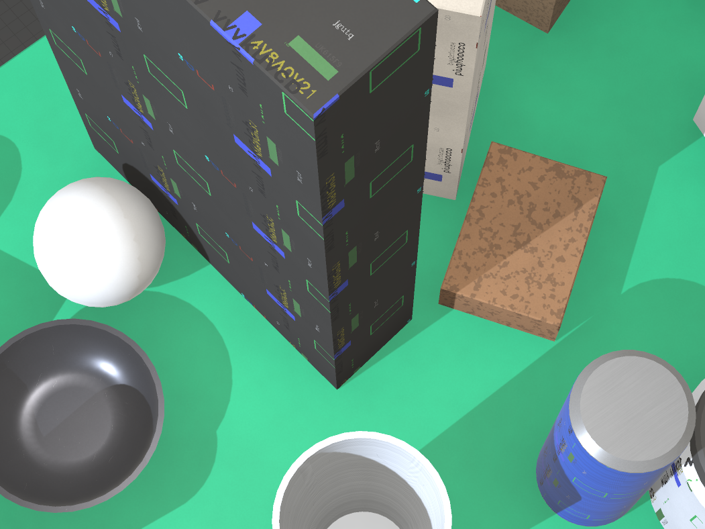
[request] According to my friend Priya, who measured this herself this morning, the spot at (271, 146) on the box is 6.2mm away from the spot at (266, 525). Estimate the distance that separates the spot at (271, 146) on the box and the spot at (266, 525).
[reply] Roughly 271mm. The 6.2mm figure must have the wrong number or unit.
